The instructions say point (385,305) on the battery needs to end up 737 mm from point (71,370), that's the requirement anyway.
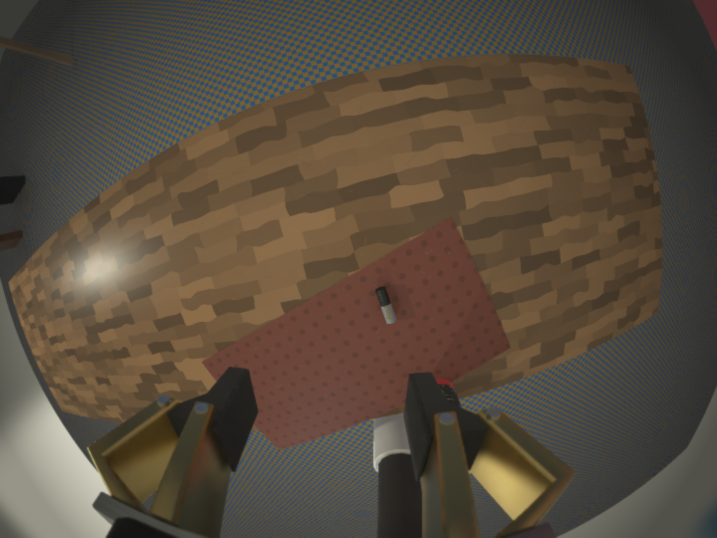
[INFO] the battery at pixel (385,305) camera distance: 370 mm
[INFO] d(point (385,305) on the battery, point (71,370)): 895 mm
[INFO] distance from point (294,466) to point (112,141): 2369 mm
